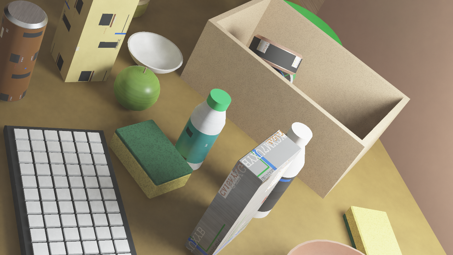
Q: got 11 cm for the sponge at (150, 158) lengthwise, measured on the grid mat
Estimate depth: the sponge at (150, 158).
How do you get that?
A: Real size ≈ 11.0 cm (given)
Edges: (126, 126), (174, 189)
Apparent size = √((174 - 126)² + (189 - 126)²) = 79 px
Focal length ≈ 660 px
Depth = focal length × real size / apparent size = 660 × 11.0 / 79 = 91.9 cm
